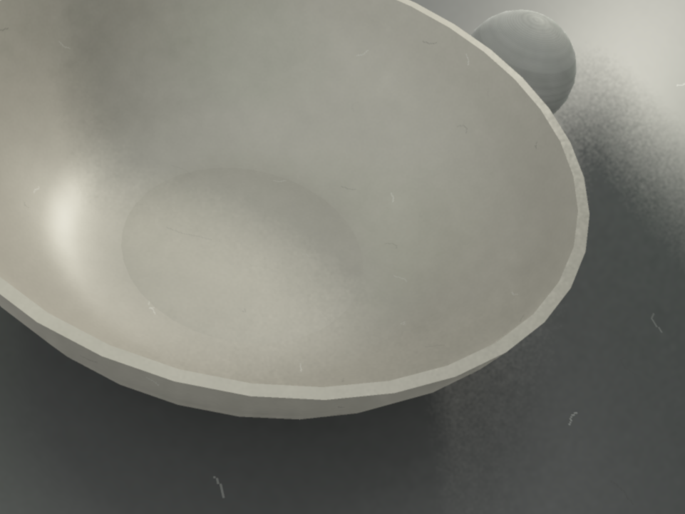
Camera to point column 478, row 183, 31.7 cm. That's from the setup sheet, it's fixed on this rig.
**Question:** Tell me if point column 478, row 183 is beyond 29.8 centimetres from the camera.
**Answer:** yes

